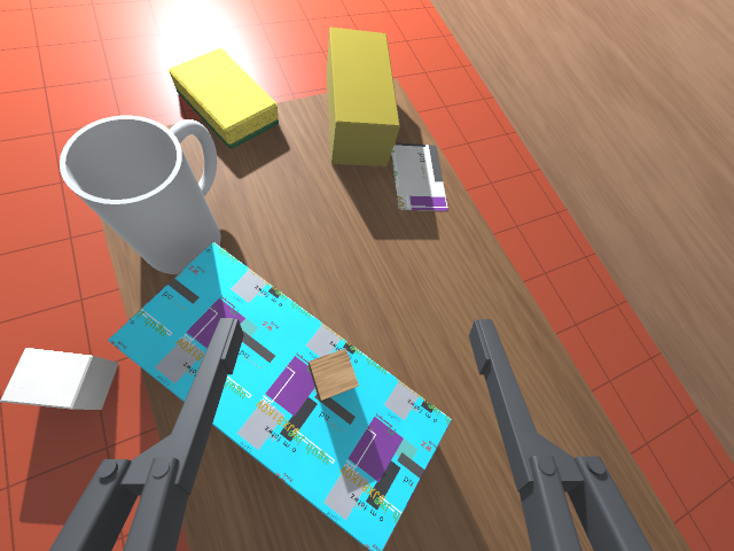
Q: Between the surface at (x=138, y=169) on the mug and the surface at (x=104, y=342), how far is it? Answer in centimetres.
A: 13.5
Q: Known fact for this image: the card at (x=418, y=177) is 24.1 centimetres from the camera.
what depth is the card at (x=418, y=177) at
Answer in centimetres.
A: 24.1
